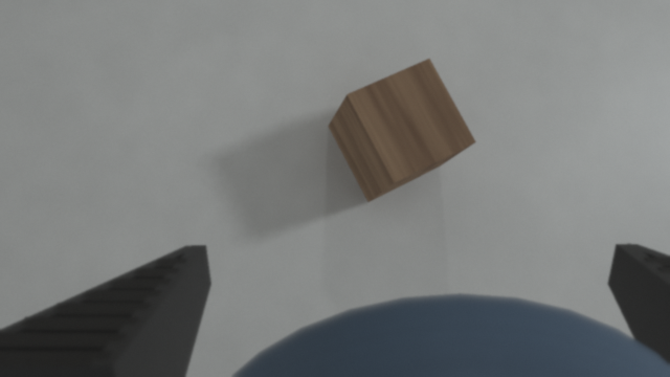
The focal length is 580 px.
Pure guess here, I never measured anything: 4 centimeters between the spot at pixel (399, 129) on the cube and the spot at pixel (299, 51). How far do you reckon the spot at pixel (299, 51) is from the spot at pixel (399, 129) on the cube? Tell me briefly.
Just about 7 centimeters.
